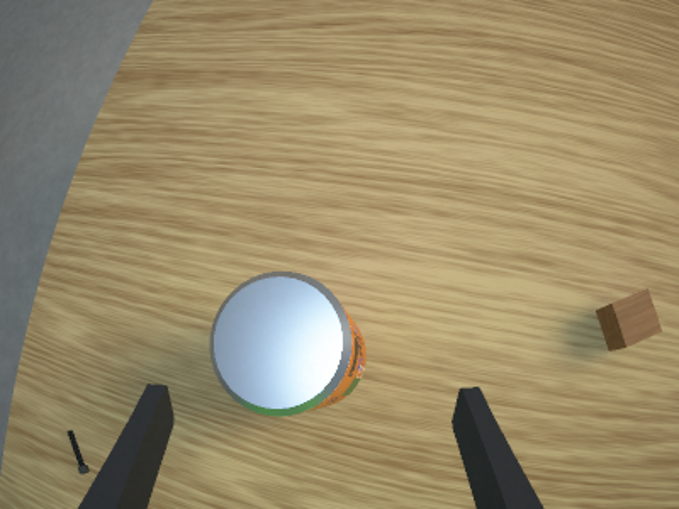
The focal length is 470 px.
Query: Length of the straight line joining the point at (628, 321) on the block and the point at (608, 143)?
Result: 15.7 cm
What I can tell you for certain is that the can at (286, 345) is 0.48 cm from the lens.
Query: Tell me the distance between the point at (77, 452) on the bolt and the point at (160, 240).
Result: 19.6 cm
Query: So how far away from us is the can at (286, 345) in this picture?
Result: 0.48 cm can't be right. It looks like about 22.5 cm.
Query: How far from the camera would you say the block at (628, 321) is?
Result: 27.8 cm
